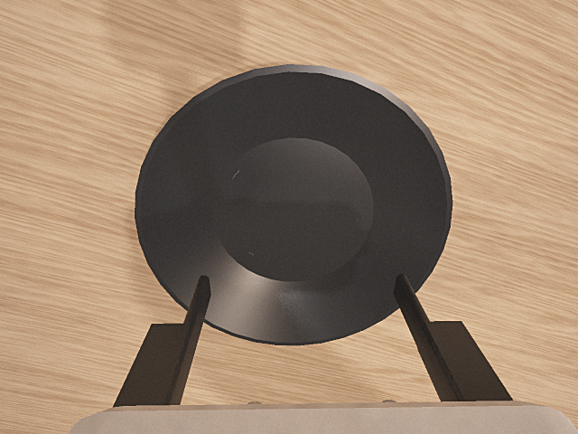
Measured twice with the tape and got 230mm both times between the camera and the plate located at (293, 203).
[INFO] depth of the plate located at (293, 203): 230mm
